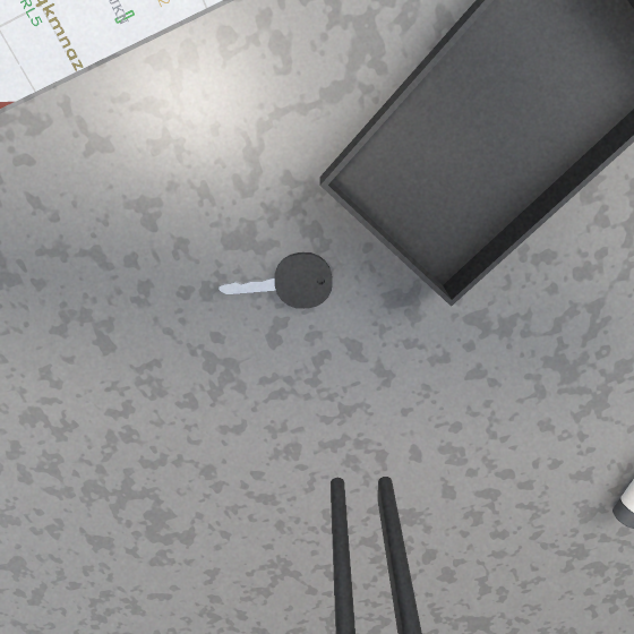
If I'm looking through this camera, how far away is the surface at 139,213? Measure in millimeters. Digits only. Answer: 222
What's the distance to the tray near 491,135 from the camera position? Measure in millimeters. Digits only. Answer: 205
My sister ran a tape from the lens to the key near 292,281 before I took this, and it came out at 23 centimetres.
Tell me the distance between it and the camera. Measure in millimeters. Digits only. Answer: 230
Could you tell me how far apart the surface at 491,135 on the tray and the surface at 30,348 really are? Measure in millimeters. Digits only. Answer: 236
